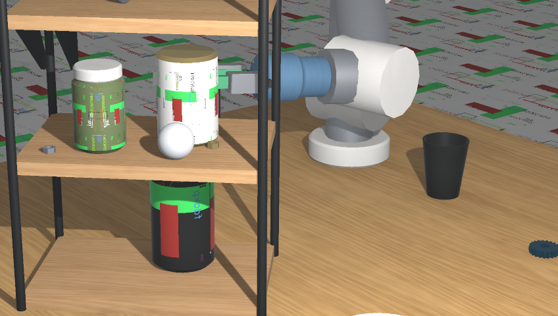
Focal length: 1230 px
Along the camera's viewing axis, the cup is 180 cm out.
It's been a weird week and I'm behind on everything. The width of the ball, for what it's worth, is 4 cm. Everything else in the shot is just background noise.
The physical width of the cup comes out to 6 cm.
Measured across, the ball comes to 4 cm.
